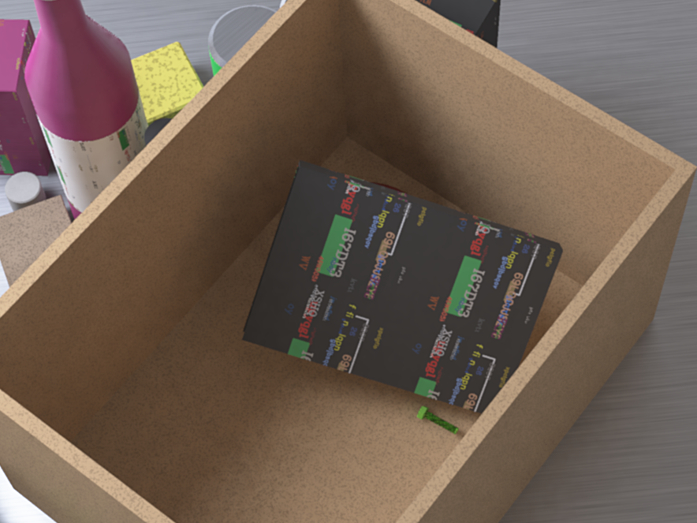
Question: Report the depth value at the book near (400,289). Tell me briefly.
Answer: The camera is 46.2in from the book near (400,289).

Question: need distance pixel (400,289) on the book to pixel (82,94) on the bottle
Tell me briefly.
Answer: The distance is about 10.3in.

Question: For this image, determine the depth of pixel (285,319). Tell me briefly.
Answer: 46.4in, roughly.

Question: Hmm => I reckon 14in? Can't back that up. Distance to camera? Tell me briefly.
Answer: About 46.4in from the camera.

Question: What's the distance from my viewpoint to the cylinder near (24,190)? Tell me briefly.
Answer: Roughly 51.4in.

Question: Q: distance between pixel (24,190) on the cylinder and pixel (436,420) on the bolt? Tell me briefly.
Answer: Around 14.9in, point to point.

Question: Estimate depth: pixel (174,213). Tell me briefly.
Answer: Somewhere near 45.5in.

